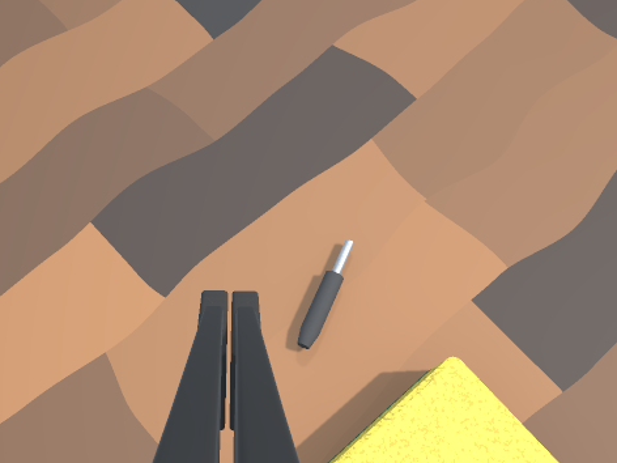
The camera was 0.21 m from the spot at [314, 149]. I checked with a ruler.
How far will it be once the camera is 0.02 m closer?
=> 0.19 m.
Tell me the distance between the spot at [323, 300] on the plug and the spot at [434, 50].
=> ~0.113 m.
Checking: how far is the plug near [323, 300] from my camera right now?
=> ~0.181 m.
